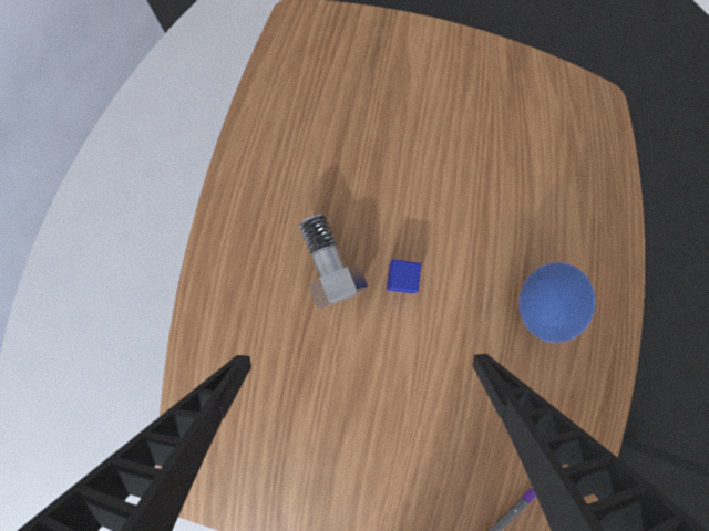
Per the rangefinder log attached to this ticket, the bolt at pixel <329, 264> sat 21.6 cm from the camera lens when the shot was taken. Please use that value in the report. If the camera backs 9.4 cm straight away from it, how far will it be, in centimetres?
31 cm

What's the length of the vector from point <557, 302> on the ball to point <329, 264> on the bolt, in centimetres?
14.6 cm

